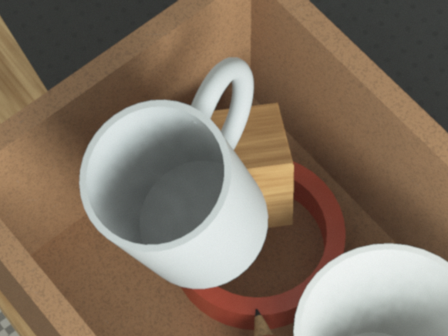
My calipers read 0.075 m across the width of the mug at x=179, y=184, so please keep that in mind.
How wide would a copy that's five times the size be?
0.375 m
